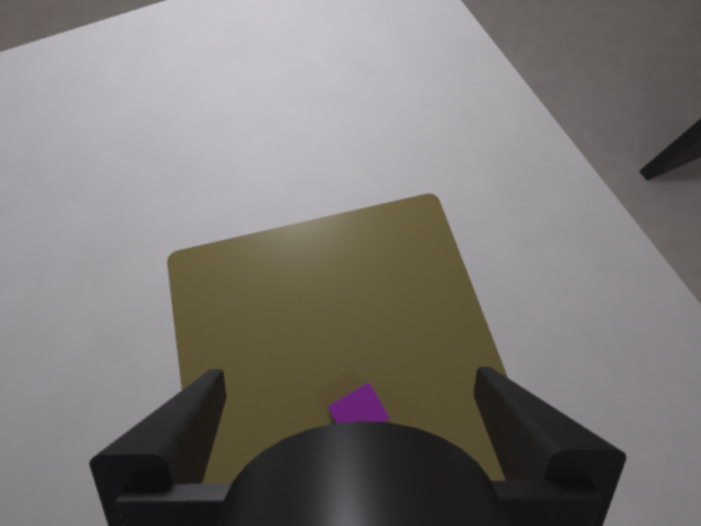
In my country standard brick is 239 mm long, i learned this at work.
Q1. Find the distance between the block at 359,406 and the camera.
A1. about 431 mm

